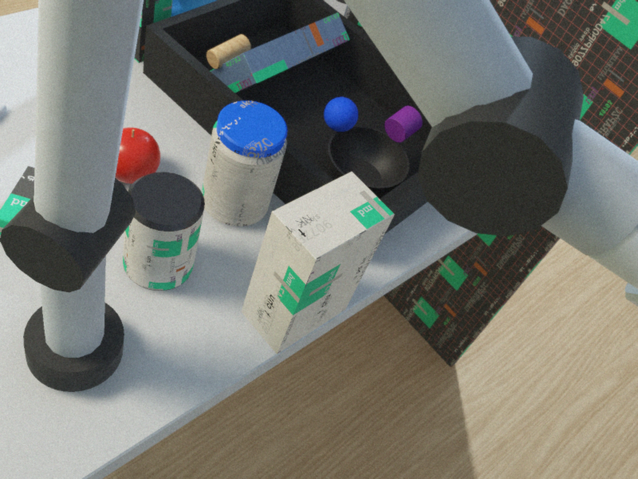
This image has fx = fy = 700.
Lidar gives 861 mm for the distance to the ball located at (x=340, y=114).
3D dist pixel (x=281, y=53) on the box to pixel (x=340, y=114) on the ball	118 mm
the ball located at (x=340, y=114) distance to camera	861 mm
